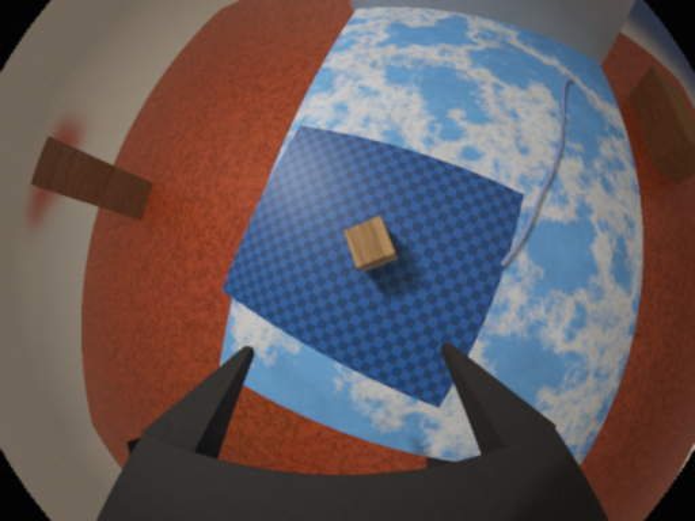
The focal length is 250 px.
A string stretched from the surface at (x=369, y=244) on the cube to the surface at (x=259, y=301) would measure 159 mm.
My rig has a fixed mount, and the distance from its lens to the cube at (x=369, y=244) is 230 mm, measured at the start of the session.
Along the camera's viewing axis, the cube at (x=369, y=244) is 230 mm out.
